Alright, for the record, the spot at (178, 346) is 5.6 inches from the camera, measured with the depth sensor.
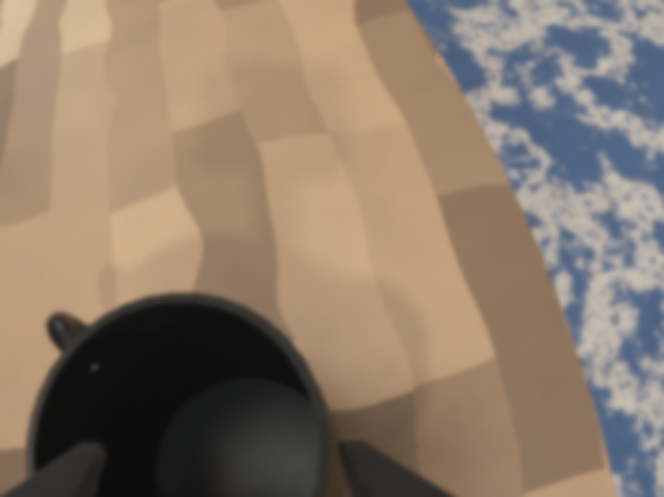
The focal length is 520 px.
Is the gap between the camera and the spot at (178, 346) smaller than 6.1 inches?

yes

